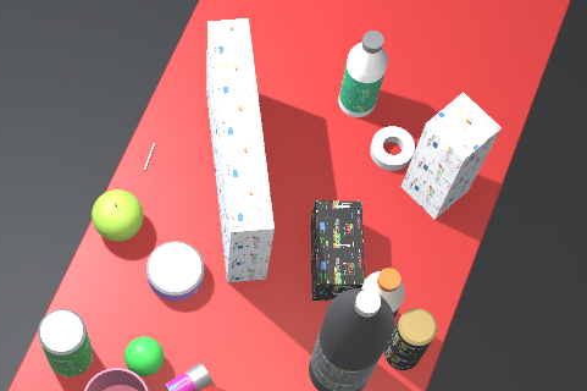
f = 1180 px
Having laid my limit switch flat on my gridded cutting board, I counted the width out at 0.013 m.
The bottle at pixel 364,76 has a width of 0.06 m.
